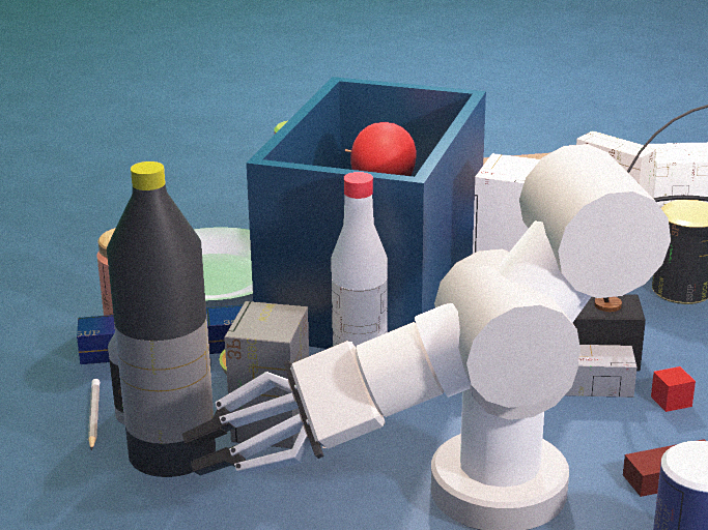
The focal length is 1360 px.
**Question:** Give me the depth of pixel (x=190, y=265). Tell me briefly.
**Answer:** Looks like 1.251 m.

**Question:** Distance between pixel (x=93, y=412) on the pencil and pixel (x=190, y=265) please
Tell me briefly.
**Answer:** Approximately 0.264 m.

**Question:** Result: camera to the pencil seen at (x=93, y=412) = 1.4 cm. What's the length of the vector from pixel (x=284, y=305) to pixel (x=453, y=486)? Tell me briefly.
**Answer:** roughly 0.266 m

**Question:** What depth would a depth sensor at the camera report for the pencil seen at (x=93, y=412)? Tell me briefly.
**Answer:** It looks closer to 1.426 m, so I'd double-check that 1.4 cm.

